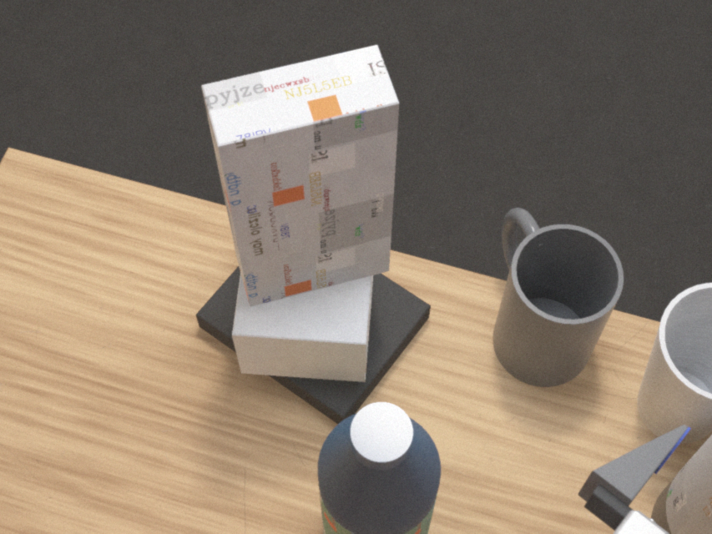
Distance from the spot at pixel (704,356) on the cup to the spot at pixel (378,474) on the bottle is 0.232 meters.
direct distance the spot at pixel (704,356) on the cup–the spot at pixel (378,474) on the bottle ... 0.232 meters
